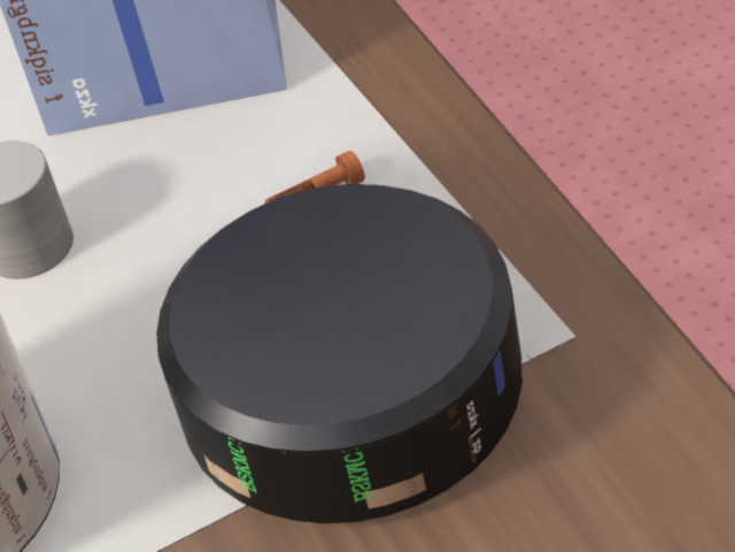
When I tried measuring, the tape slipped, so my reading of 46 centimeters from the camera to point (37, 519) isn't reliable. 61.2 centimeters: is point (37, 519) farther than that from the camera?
No.
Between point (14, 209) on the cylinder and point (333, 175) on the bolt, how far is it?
Approximately 8.6 centimeters.
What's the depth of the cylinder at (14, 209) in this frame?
Approximately 49.9 centimeters.
